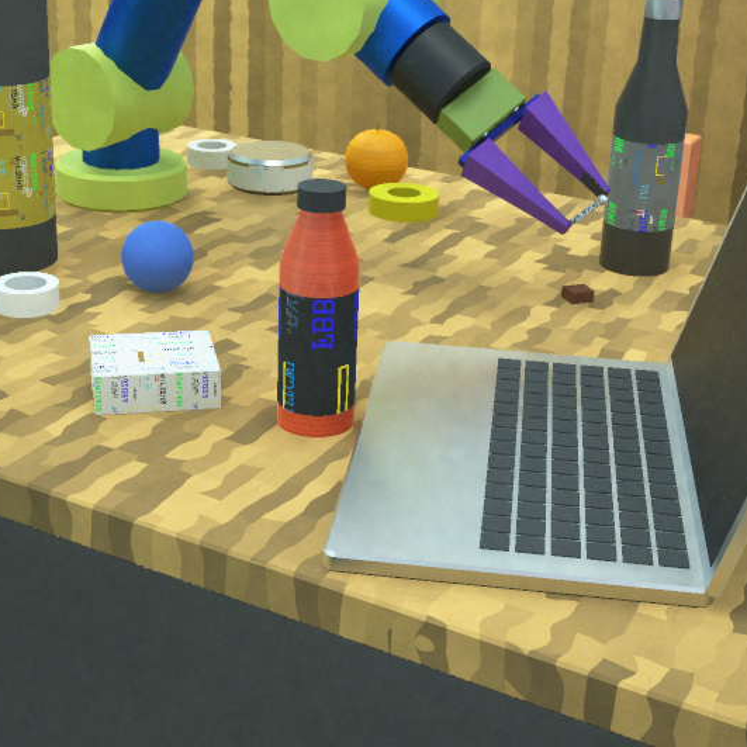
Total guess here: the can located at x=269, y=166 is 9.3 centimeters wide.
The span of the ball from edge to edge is 5.5 centimeters.
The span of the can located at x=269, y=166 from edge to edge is 8.2 centimeters.
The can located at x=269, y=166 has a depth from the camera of 138.9 centimeters.
